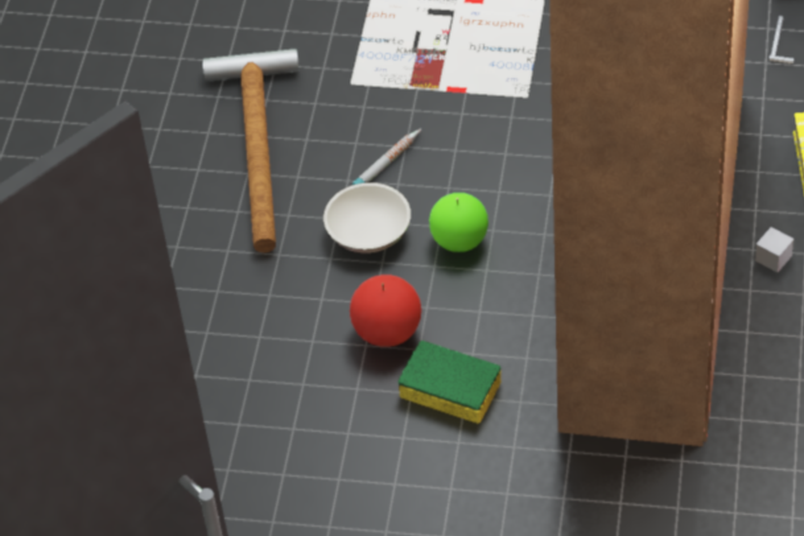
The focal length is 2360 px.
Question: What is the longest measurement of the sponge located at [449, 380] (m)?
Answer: 0.1 m

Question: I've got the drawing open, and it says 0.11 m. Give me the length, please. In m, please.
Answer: 0.11 m

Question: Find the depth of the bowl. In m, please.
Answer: 2.98 m

